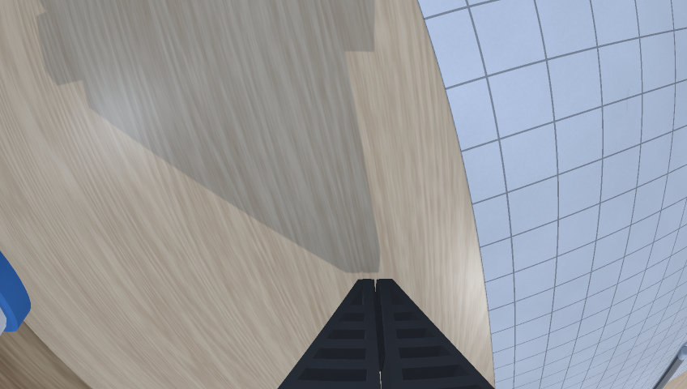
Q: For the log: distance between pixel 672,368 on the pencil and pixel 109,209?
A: 46.6 centimeters
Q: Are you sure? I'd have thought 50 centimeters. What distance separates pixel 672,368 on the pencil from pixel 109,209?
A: 46.6 centimeters
